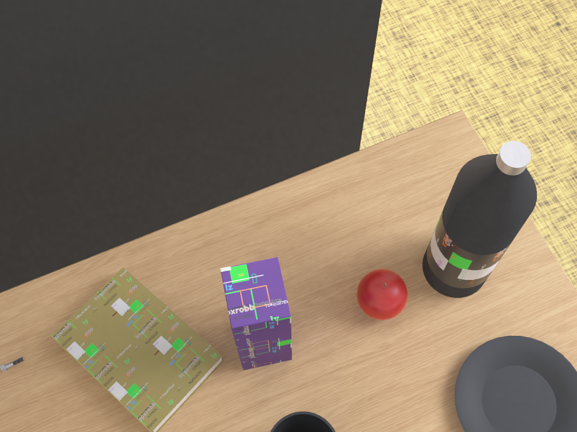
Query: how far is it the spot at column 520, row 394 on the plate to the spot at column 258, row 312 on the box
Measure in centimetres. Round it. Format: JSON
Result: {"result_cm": 37}
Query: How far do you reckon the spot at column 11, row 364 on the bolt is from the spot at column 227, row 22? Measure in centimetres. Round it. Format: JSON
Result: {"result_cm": 58}
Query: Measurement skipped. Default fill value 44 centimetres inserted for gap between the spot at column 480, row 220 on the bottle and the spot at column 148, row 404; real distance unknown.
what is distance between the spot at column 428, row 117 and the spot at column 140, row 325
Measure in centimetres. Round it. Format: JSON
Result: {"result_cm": 116}
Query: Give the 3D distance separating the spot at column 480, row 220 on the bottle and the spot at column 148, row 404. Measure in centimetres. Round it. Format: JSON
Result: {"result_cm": 45}
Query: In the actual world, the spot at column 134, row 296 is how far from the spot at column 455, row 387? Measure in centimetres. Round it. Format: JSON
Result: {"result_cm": 42}
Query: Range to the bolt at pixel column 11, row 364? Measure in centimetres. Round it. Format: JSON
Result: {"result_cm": 96}
